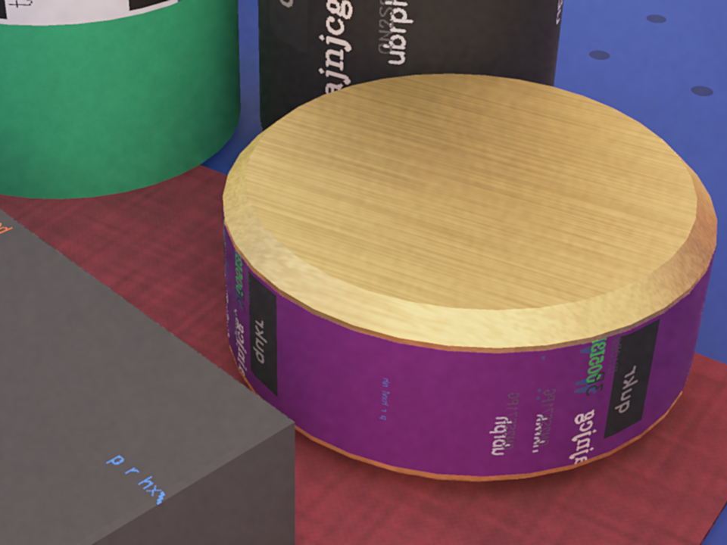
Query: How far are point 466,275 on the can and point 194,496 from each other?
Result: 56 millimetres
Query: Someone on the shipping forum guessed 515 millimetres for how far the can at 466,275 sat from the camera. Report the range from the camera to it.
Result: 220 millimetres
